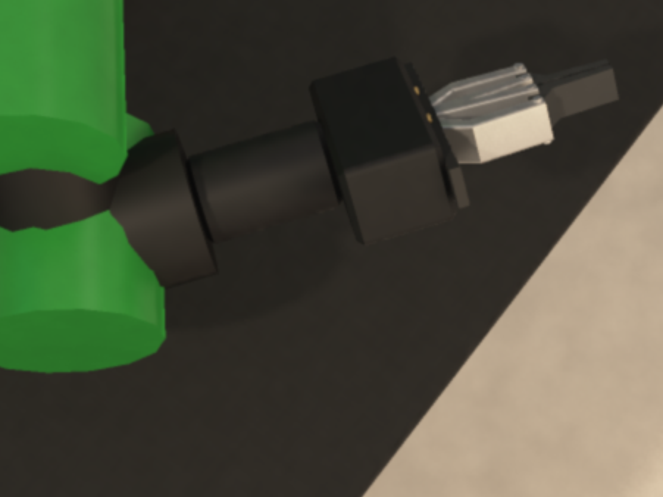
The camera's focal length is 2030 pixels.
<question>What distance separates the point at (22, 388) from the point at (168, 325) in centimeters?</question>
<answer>I'd say 9 centimeters.</answer>
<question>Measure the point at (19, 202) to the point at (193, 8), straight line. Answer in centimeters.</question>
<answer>It comes to 32.5 centimeters.</answer>
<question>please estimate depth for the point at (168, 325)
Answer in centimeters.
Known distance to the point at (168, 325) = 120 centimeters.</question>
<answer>That's 120 centimeters.</answer>
